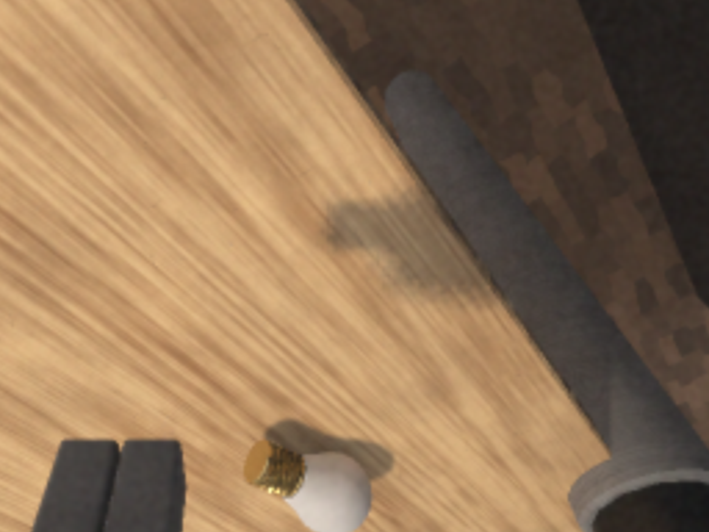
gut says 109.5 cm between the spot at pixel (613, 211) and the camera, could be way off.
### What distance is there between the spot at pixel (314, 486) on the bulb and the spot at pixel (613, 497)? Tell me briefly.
Approximately 18.7 cm.

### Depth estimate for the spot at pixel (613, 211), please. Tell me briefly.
Approximately 118.9 cm.

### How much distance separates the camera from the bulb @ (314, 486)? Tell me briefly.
It's roughly 28.7 cm from the lens.

